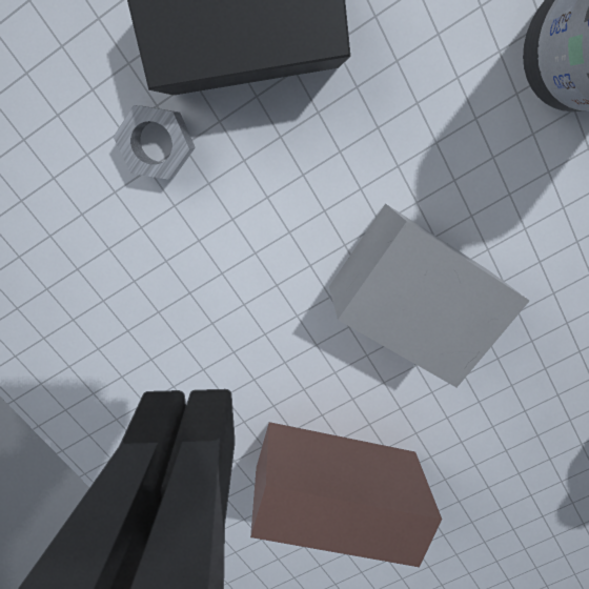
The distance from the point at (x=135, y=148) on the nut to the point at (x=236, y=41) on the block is 7.9 cm.
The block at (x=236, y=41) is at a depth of 18.8 cm.
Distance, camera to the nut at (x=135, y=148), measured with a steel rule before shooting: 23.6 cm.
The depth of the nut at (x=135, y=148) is 23.6 cm.
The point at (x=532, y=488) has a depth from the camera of 33.2 cm.
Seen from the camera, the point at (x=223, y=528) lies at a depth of 8.8 cm.
